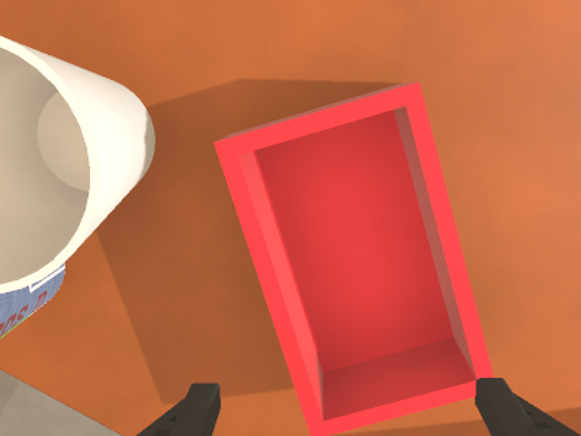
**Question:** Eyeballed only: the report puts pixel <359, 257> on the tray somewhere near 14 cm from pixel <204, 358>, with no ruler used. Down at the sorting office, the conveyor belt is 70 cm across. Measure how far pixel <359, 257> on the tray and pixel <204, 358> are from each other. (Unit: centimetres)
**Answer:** 10 centimetres

